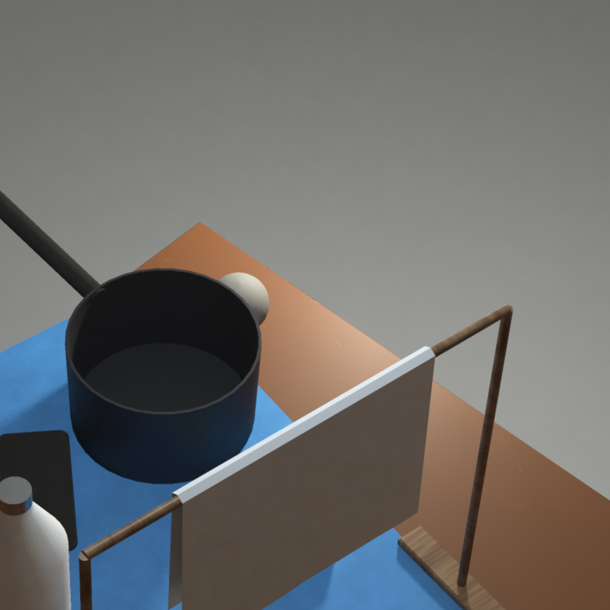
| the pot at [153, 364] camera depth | 8.2 feet |
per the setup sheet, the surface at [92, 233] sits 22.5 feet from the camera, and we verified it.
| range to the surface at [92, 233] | 22.5 feet |
